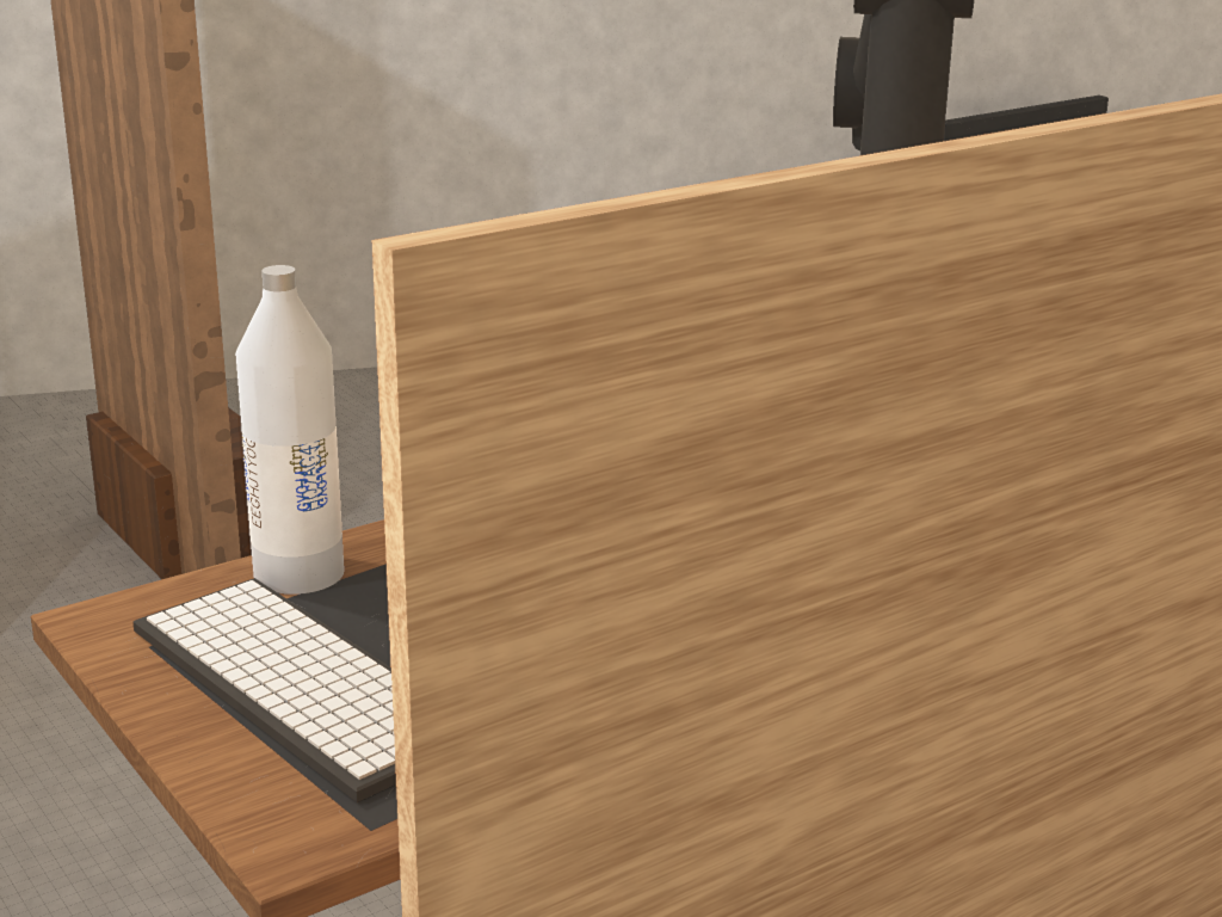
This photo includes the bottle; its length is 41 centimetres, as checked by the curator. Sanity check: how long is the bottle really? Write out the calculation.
True size = 41.0 cm (from the question)
There's nothing to calculate: the length is 41.0 cm.
